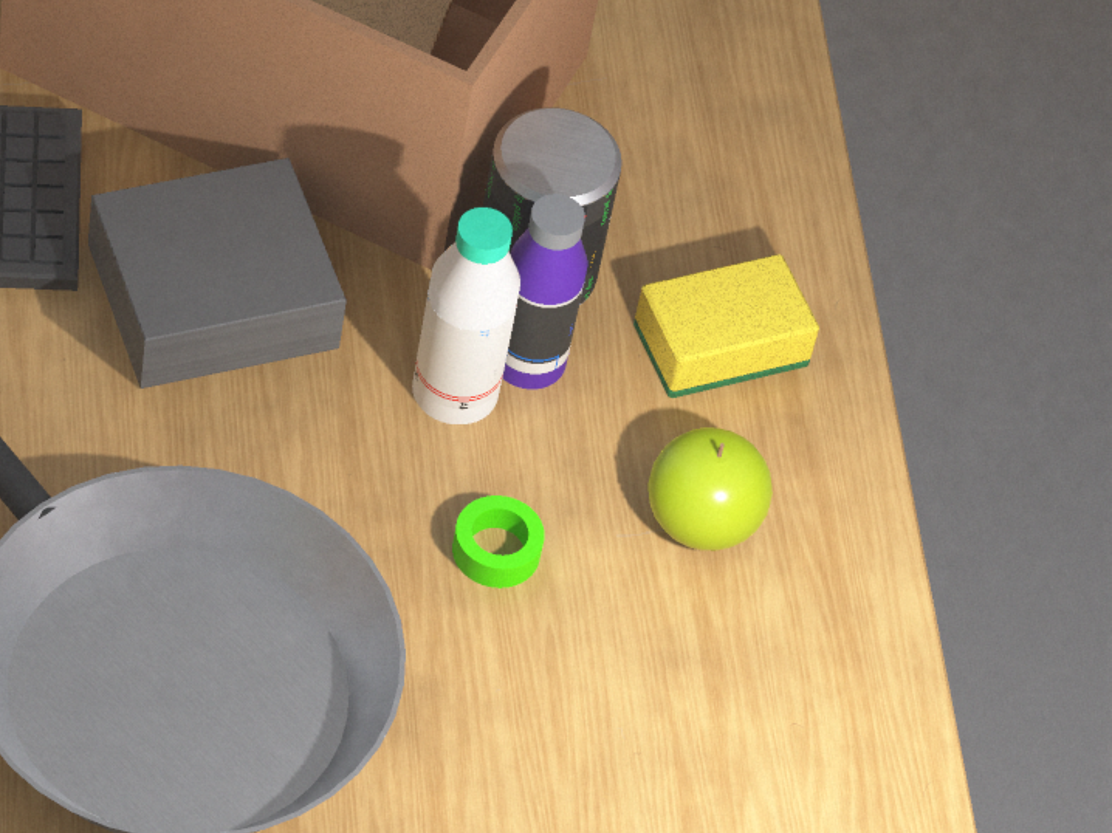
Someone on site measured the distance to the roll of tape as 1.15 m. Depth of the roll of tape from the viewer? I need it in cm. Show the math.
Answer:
Depth ≈ 115.0 cm (from the question)
Answer: 115.0 cm
